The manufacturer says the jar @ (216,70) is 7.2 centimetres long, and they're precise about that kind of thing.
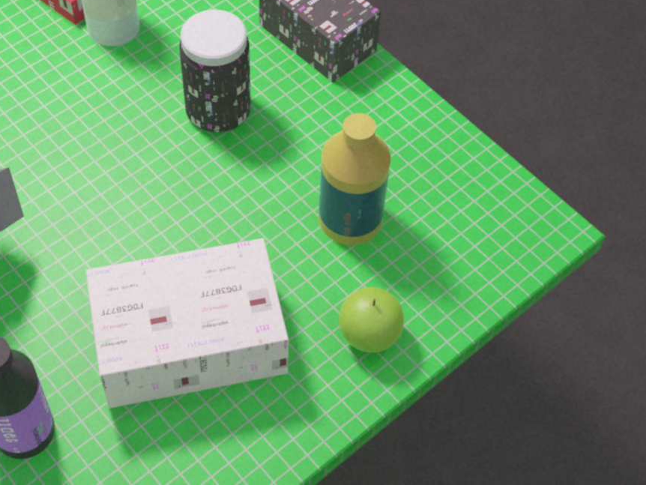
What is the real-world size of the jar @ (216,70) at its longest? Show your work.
Actual size ≈ 7.2 cm, as given
So the length is 7.2 cm.
